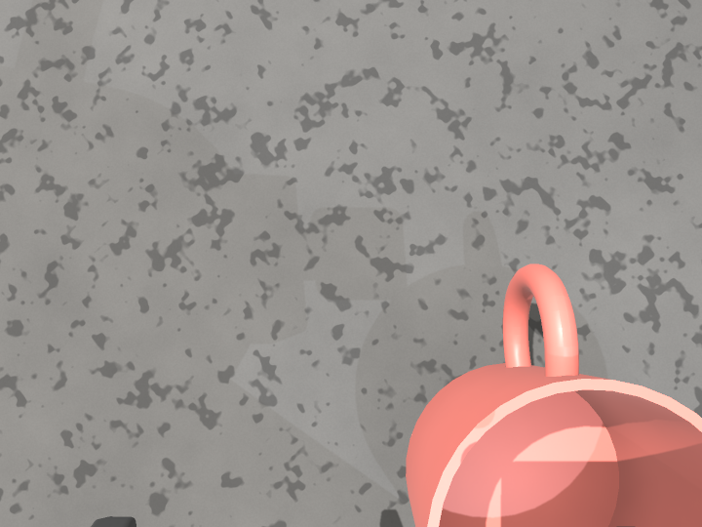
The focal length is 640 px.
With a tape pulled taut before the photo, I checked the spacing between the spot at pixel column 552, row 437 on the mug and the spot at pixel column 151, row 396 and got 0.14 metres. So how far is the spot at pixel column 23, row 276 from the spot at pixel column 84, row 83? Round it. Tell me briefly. It comes to 0.08 metres.
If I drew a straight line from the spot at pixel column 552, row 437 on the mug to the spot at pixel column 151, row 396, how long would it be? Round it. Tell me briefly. The answer is 0.14 metres.
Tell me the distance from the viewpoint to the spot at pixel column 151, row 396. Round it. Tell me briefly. 0.23 metres from the camera.
